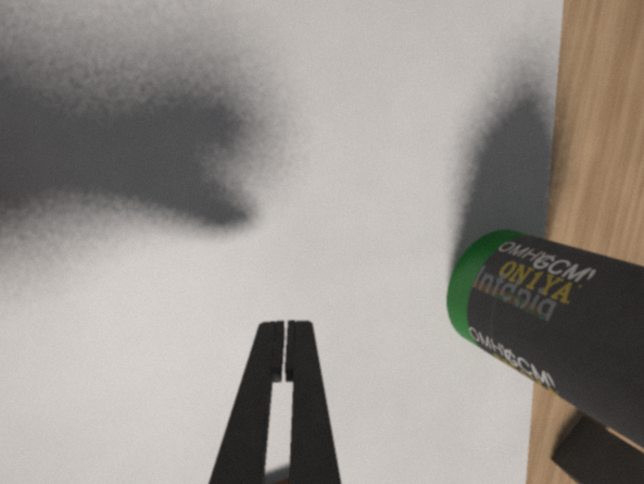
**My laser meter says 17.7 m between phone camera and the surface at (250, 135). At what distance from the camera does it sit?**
About 17.7 cm, going by the photo. Is 17.7 m a typo?

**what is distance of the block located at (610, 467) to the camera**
27 cm.

